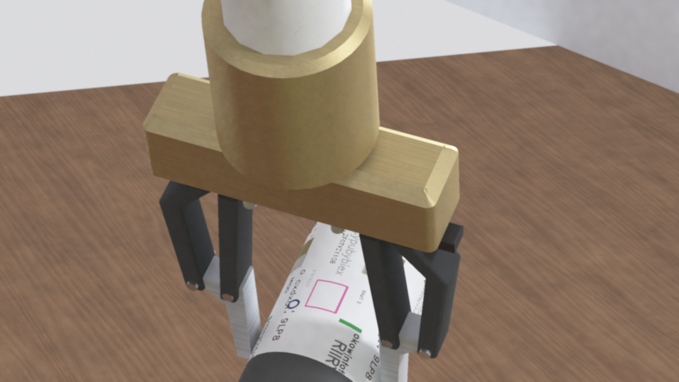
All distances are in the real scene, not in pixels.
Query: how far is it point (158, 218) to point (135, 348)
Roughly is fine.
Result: Approximately 52 centimeters.
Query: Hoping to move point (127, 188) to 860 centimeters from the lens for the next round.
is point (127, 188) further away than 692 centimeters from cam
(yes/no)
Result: No.
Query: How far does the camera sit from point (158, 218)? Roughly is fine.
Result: Approximately 425 centimeters.
